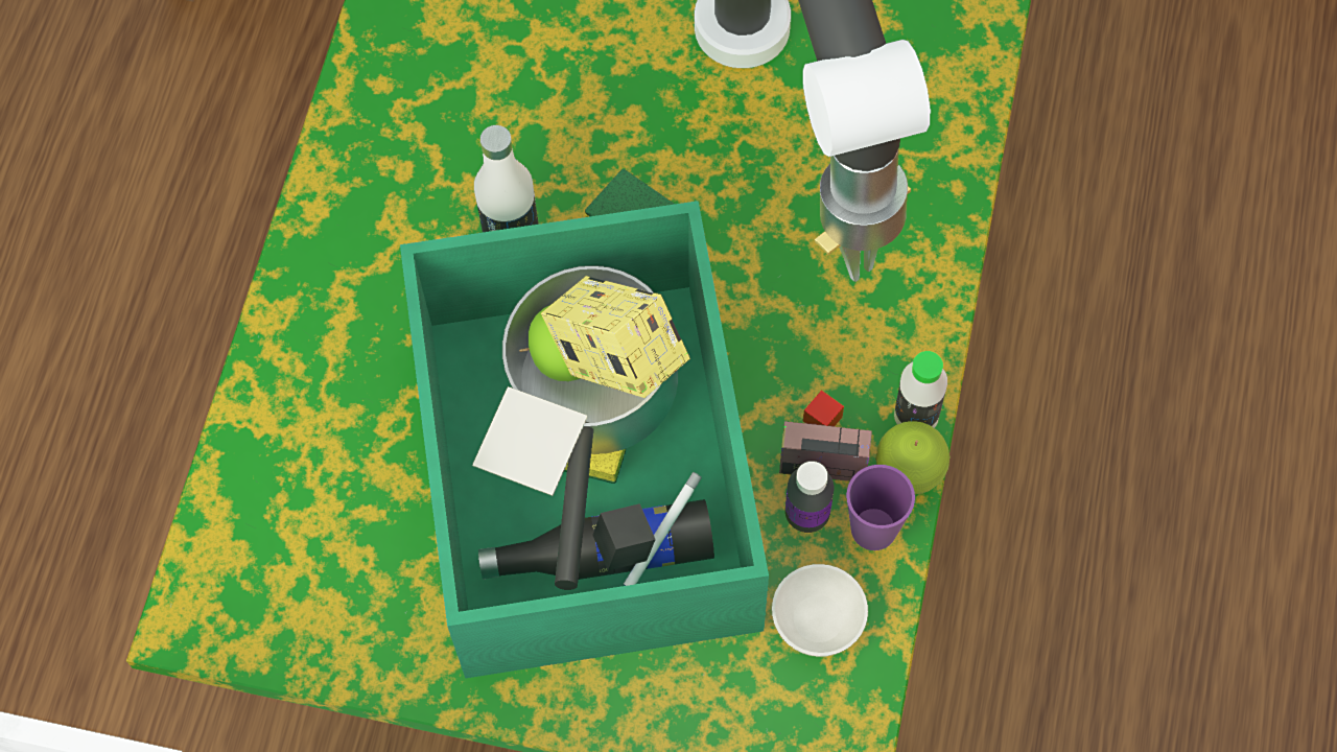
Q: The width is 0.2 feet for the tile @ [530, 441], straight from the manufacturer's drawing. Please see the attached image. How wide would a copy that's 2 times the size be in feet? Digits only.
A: 0.4
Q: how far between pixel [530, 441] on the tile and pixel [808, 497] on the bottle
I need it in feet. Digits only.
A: 0.7
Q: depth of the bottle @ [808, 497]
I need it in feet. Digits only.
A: 5.2
